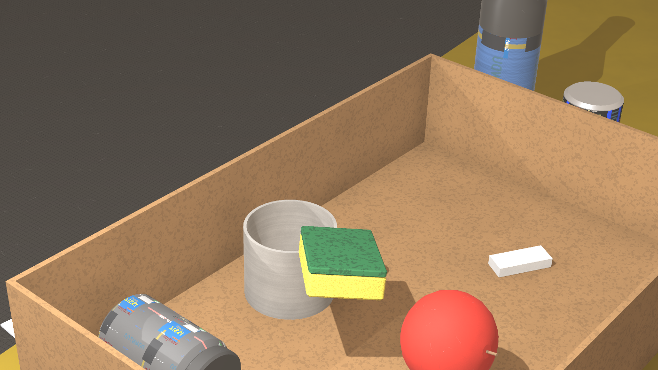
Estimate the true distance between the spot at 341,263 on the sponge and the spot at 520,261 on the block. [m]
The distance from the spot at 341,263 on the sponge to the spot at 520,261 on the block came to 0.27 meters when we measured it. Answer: 0.27 meters
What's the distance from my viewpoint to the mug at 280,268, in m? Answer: 0.99 meters
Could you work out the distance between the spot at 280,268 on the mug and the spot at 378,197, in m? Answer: 0.25 meters
